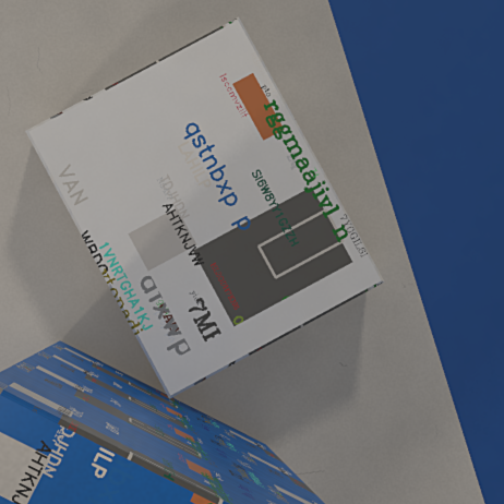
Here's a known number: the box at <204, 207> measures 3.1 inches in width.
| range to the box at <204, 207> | 15.3 inches |
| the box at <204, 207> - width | 3.1 inches |
